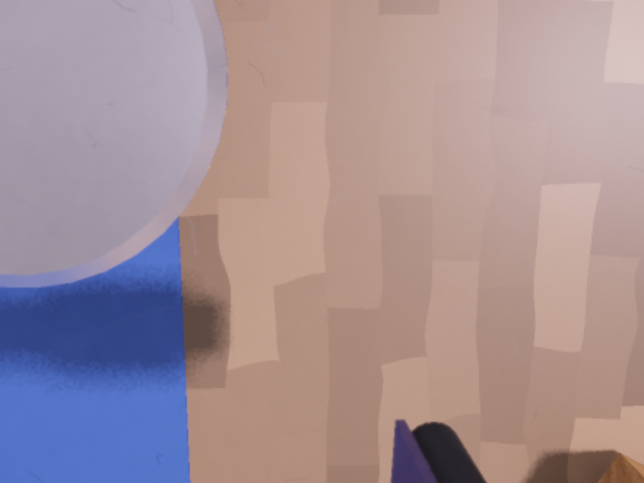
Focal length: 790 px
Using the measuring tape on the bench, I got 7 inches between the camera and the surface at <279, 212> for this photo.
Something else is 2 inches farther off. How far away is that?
9 inches.
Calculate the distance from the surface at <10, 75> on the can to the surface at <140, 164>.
1 inch.
